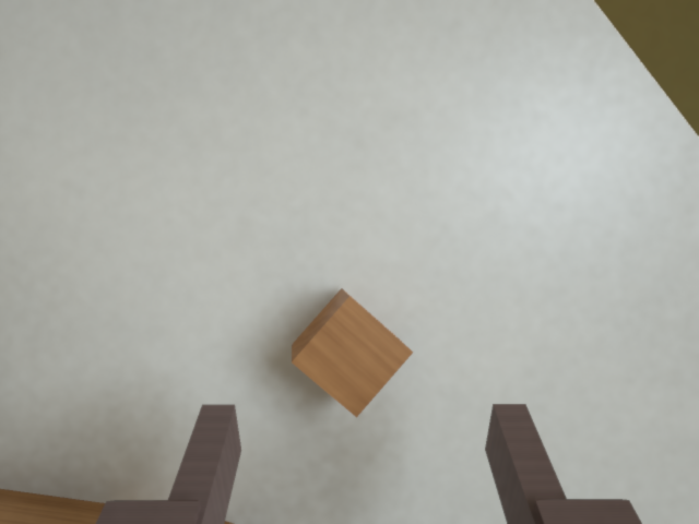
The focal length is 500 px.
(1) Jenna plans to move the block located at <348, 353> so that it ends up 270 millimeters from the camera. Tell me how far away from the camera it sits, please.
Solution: Approx. 143 millimeters
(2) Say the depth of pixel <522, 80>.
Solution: Approx. 171 millimeters
